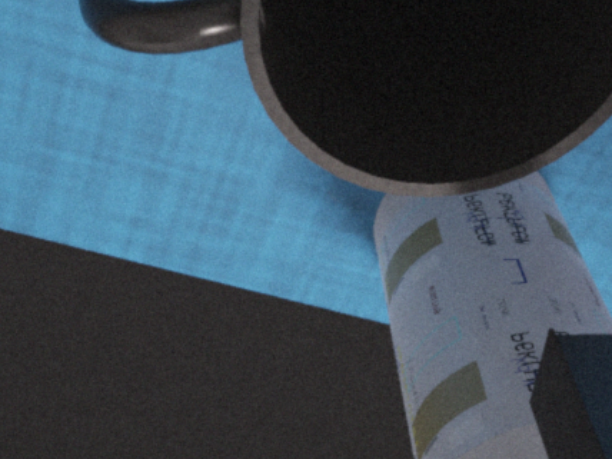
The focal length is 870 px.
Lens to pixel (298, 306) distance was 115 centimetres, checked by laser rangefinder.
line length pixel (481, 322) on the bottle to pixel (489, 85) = 6 centimetres.
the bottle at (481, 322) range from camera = 21 centimetres.
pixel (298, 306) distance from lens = 115 centimetres.
